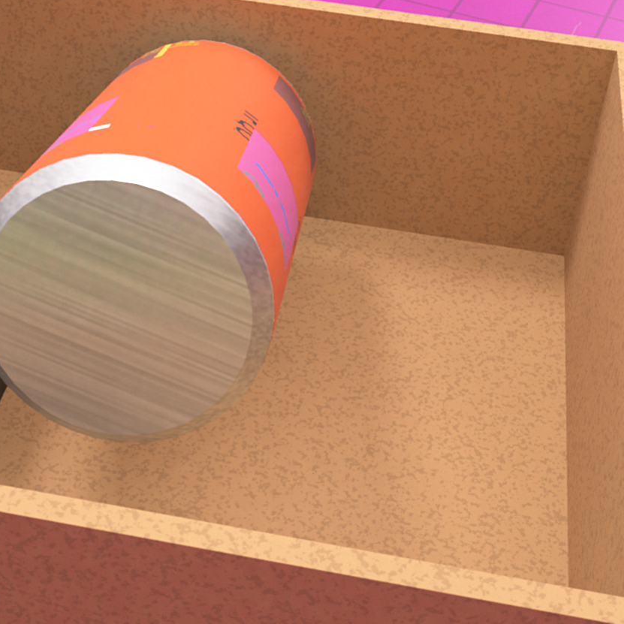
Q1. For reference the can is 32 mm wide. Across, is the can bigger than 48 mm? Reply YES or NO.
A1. NO

